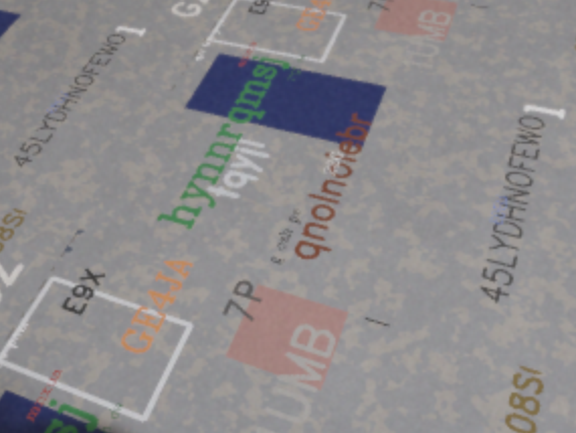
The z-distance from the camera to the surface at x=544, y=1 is 49.8 cm.
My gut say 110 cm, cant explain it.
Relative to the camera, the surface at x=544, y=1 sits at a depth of 49.8 cm.
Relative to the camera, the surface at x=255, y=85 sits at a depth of 43.2 cm.
